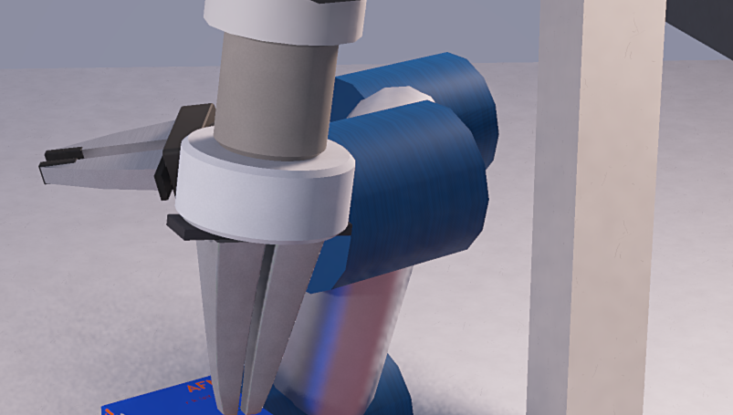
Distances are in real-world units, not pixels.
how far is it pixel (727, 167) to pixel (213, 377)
About 160 inches apart.
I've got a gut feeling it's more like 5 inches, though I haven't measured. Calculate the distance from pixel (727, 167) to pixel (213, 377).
Somewhere around 160 inches.
